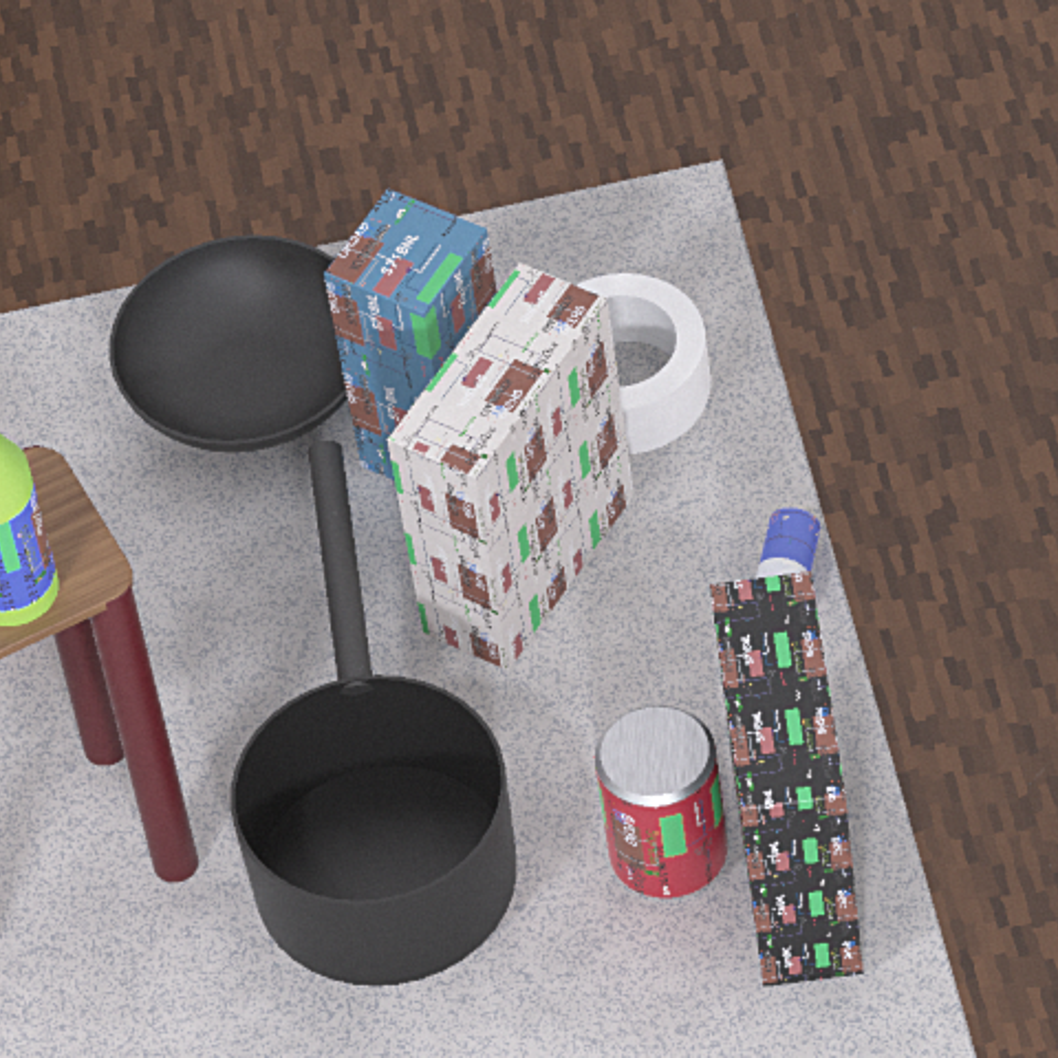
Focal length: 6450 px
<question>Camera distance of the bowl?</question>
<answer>4.28 m</answer>
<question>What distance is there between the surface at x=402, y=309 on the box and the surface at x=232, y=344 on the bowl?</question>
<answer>0.27 m</answer>
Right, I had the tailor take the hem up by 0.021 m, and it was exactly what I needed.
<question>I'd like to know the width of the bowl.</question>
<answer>0.15 m</answer>
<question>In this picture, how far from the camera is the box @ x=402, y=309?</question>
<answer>4.03 m</answer>
